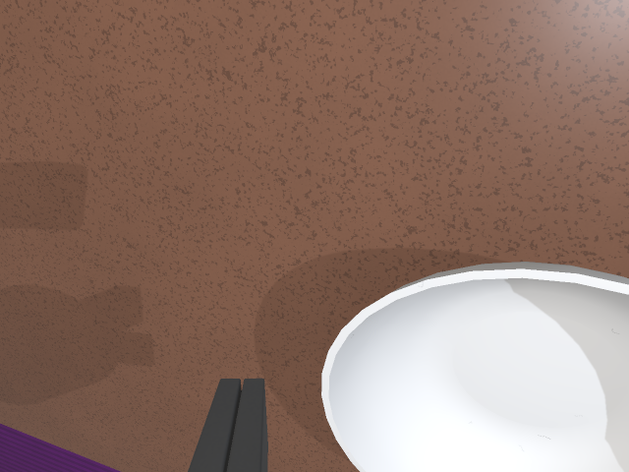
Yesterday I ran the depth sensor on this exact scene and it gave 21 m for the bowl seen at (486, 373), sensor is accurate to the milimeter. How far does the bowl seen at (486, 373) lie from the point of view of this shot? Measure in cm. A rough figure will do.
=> I think there's been a mix-up: it looks like 21 centimeters, not 21 m.
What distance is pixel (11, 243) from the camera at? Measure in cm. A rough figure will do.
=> 29 centimeters.
